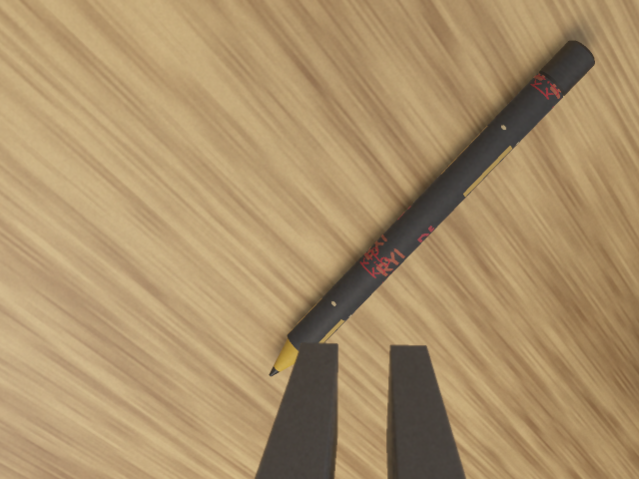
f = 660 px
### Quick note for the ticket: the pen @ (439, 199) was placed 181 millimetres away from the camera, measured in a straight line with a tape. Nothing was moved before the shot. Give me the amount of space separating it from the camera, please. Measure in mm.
181 millimeters

